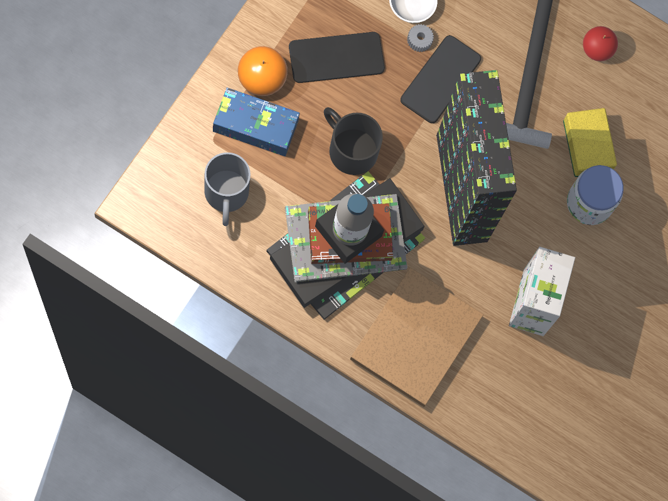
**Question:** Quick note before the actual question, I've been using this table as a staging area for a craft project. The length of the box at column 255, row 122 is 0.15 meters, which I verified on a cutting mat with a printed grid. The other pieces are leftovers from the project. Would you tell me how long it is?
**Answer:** 0.15 meters

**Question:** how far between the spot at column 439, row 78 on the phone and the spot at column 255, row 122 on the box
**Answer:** About 0.38 meters

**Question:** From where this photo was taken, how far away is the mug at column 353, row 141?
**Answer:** About 3.68 meters

